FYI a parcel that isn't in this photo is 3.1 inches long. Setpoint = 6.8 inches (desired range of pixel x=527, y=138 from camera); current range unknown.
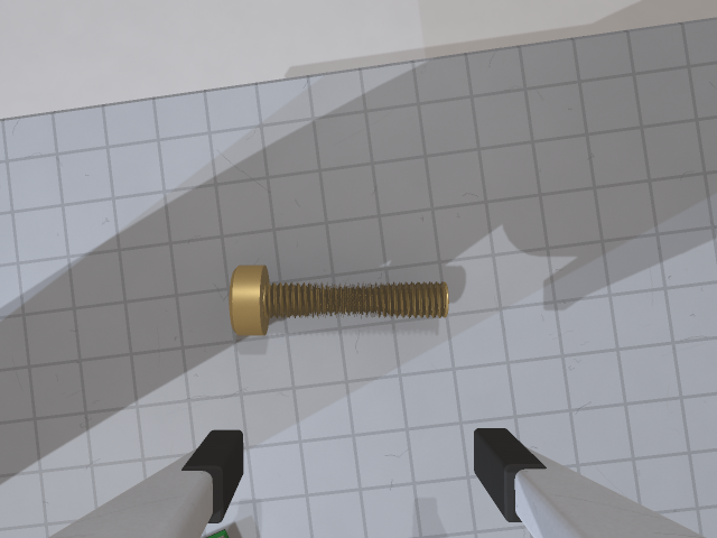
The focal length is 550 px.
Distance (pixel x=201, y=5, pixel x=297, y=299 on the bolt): 42.5 inches
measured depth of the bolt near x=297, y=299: 9.1 inches
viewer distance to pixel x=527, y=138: 10 inches
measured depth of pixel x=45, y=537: 9.7 inches
